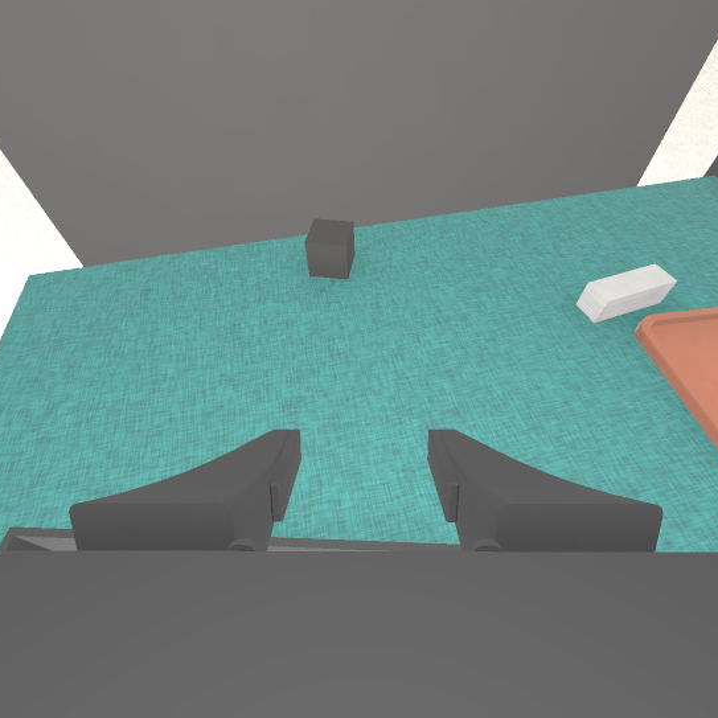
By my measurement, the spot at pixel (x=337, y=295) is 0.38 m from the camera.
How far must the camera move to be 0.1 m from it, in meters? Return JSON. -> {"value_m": 0.28}
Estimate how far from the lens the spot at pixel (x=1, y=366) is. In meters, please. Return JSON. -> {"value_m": 0.335}
